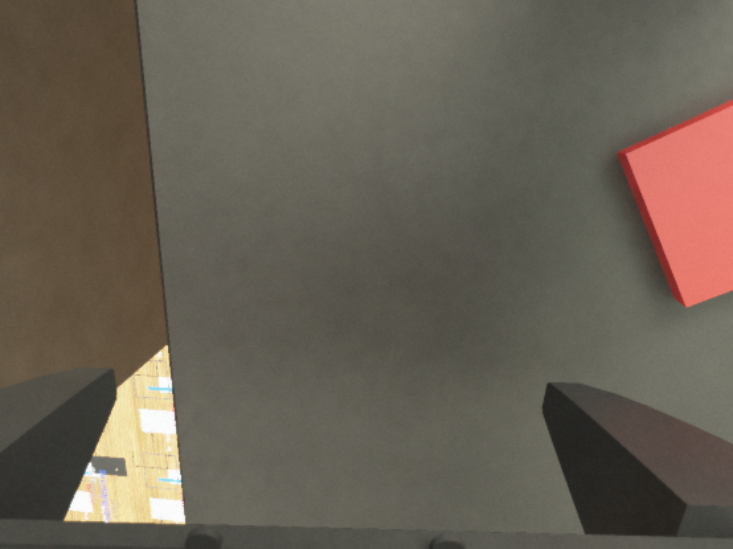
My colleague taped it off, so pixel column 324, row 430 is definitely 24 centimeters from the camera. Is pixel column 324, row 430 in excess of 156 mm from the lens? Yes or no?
Yes.
